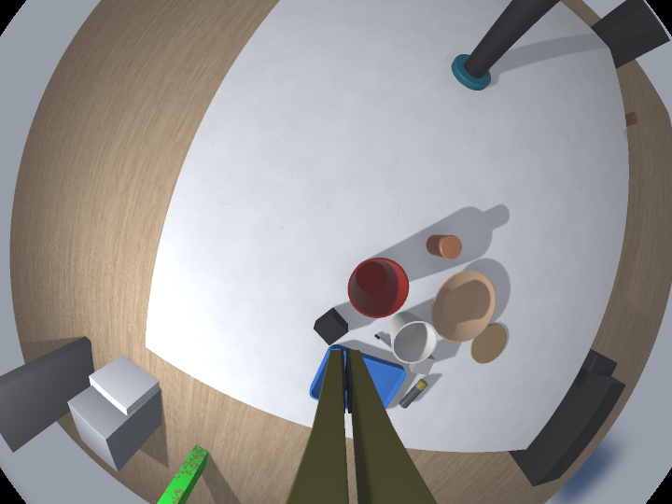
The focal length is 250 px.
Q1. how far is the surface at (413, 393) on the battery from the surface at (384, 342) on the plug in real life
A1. 13.6 centimetres

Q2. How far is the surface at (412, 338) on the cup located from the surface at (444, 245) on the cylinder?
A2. 18 centimetres

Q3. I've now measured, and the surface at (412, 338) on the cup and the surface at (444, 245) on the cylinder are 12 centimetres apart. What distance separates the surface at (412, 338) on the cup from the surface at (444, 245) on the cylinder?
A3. 12 centimetres

